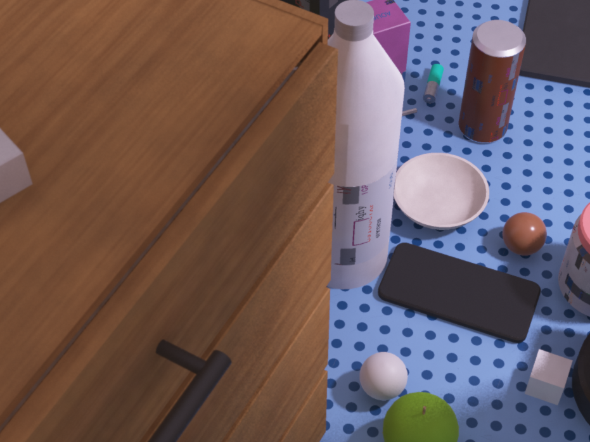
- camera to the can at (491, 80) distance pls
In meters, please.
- 1.094 metres
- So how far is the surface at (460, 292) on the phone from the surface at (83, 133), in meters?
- 0.573 metres
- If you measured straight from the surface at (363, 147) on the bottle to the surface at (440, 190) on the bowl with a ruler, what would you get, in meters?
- 0.25 metres
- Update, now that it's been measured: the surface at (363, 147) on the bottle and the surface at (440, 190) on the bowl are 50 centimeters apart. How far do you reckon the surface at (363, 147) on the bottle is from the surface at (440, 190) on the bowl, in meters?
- 0.5 metres
